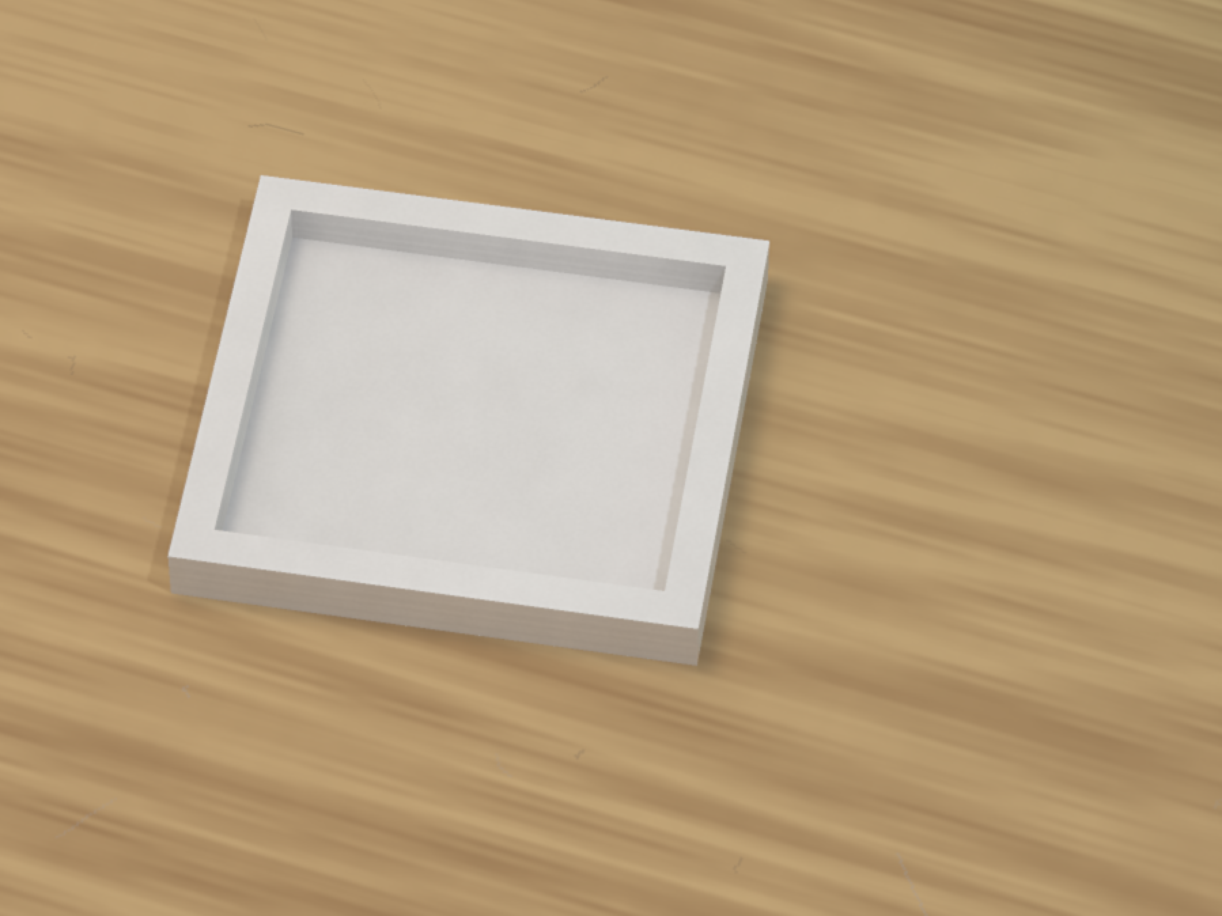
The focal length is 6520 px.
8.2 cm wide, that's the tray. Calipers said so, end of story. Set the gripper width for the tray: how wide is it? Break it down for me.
Actual size = 8.2 cm (your figure)
No estimate is needed, so the answer is 8.2 cm.
